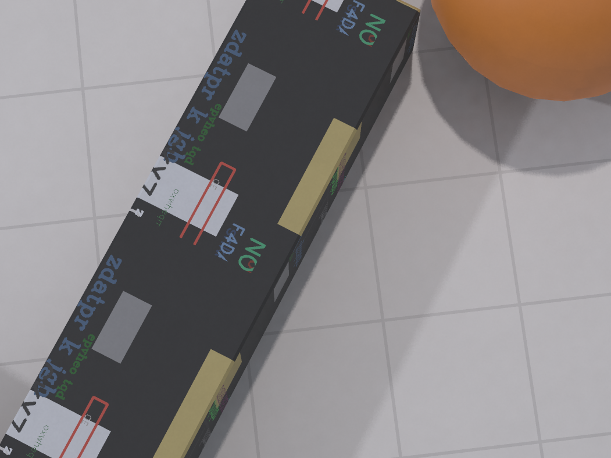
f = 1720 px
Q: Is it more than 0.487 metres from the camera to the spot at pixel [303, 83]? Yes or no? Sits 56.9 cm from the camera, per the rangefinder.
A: yes
